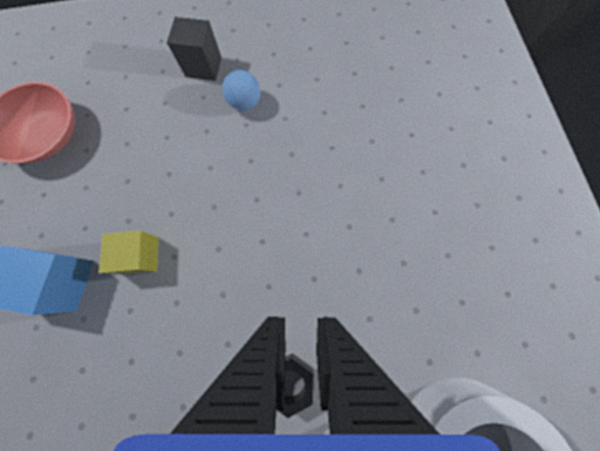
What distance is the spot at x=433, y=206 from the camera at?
around 30 centimeters
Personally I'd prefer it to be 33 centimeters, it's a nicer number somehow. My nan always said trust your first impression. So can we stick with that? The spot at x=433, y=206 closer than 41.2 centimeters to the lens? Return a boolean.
true
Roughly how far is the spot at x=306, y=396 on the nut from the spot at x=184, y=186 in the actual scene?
around 22.6 centimeters
